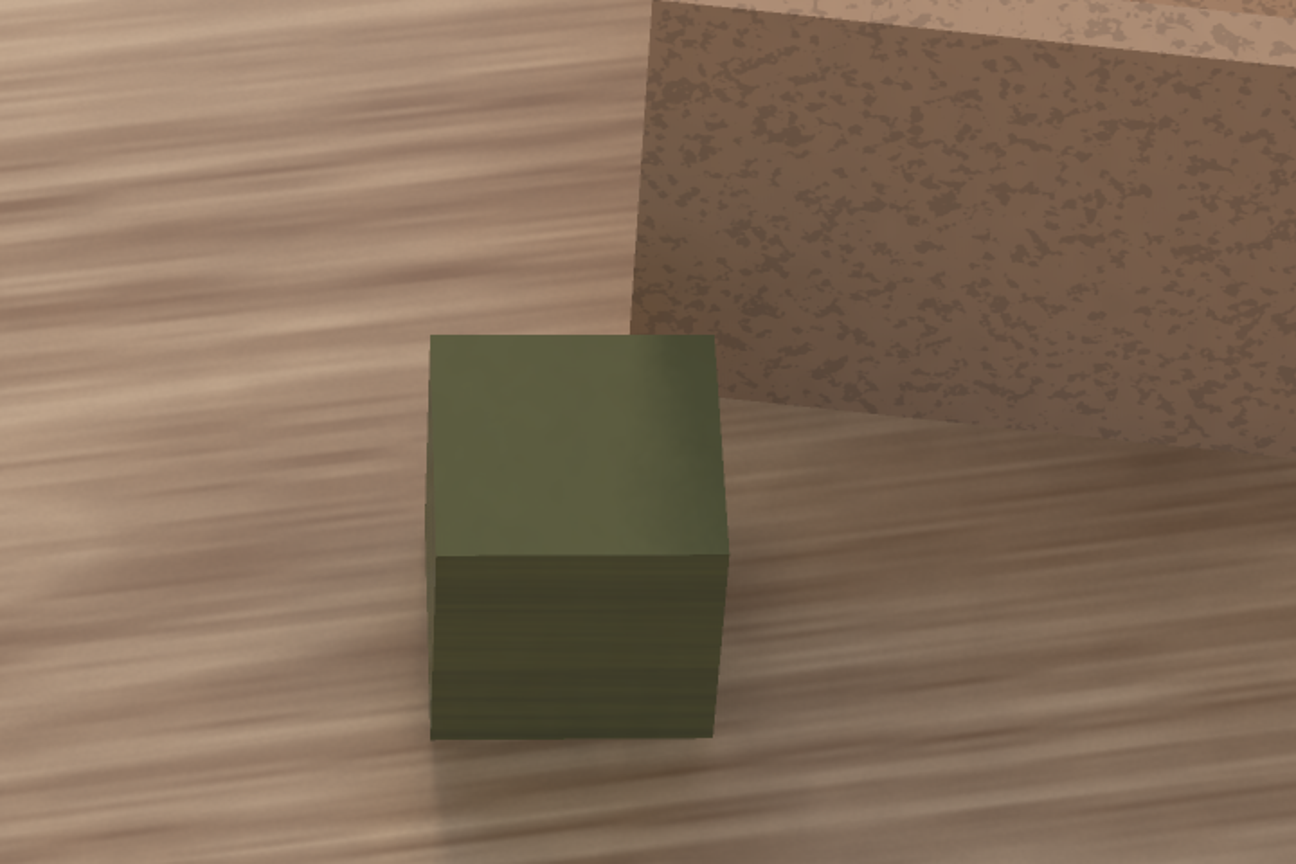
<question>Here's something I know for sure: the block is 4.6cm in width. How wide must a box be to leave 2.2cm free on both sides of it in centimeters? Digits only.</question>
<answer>9</answer>
